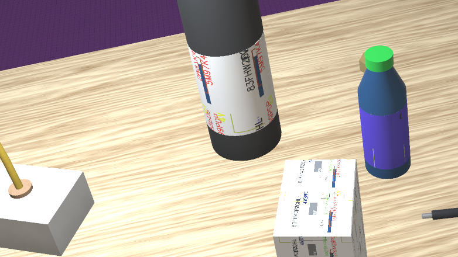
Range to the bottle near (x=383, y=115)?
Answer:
About 87.3 centimetres from the camera.
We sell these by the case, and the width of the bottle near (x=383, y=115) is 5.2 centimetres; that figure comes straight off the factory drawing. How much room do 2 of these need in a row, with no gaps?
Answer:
That would be 10.4 centimetres.
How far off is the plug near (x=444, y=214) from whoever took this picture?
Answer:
86.8 centimetres from the camera.
